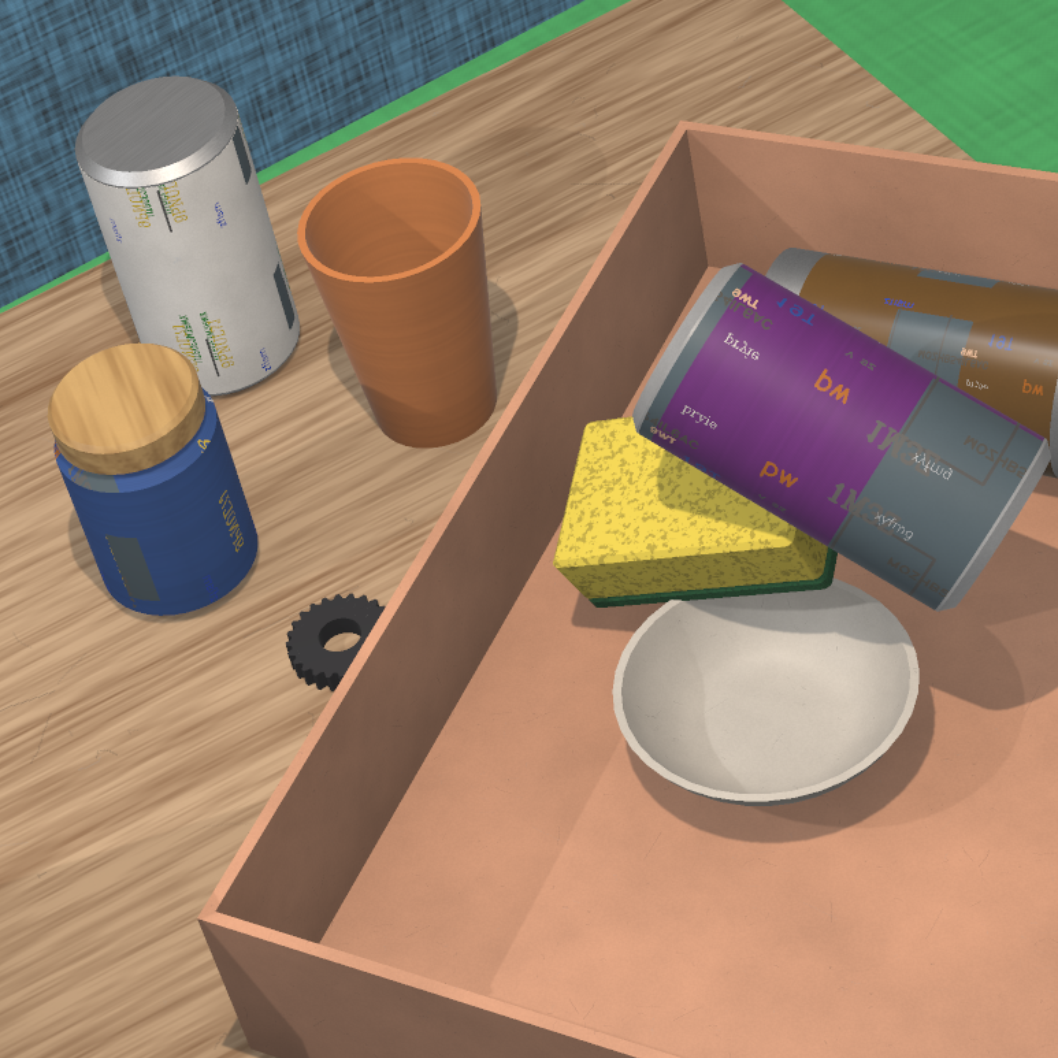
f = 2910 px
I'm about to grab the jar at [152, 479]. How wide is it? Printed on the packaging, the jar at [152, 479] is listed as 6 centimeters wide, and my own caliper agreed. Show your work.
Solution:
Actual size ≈ 6.0 cm (your figure)
No estimate is needed, so the answer is 6.0 cm.
